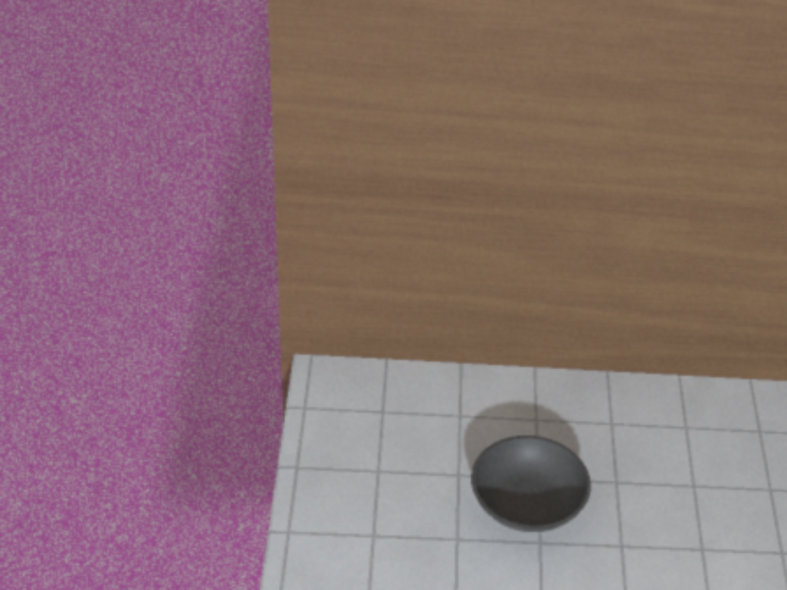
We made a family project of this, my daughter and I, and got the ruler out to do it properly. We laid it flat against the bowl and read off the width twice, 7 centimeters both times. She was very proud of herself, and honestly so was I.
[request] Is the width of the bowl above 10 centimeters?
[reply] no
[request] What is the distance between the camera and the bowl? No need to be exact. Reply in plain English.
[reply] Depth: 83 centimeters.
